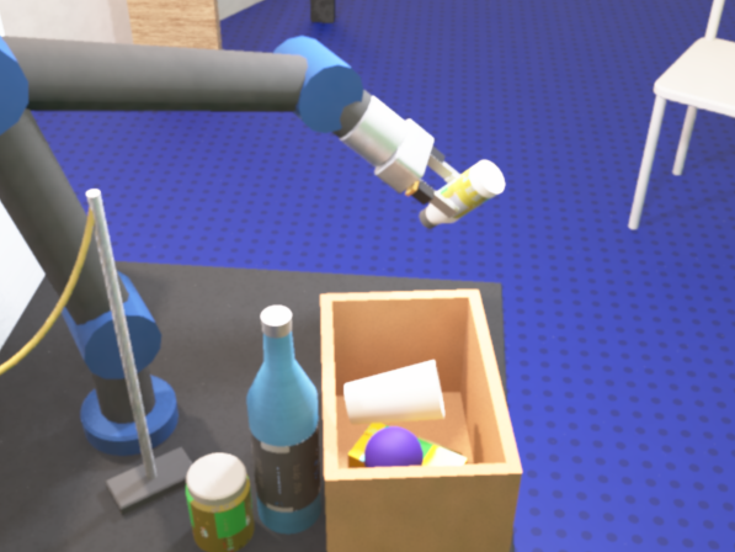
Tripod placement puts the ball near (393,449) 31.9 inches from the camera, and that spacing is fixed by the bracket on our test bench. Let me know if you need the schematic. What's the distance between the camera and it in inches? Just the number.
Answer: 31.9
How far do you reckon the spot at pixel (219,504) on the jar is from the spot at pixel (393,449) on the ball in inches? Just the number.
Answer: 6.3
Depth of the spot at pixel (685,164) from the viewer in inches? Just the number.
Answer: 98.3
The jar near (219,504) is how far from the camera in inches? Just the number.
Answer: 31.9
